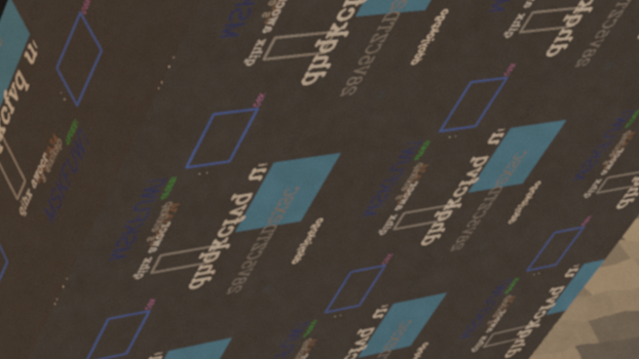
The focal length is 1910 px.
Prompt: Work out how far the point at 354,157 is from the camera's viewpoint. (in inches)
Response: 17.4in

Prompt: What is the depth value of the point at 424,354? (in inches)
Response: 21.7in

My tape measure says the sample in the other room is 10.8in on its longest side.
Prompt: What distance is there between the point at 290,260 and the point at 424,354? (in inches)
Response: 3.9in

